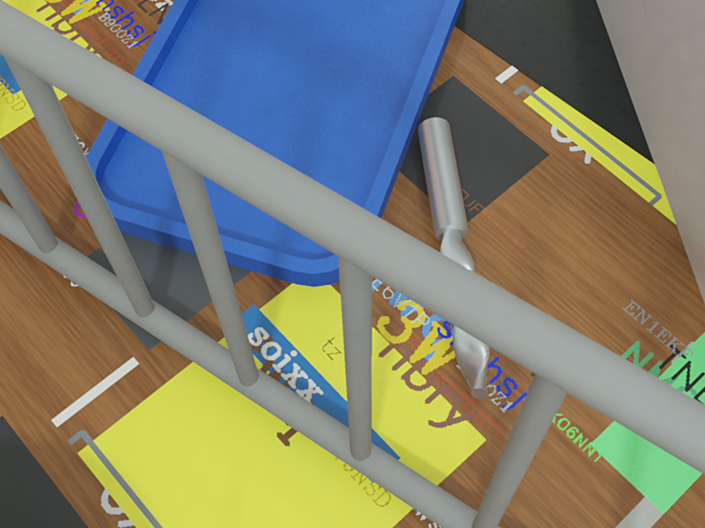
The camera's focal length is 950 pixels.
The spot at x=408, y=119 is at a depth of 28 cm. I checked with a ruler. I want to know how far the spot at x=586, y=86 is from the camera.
29 cm.
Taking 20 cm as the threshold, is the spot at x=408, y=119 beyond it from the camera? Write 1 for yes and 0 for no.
1
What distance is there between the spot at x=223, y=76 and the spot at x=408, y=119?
6 cm
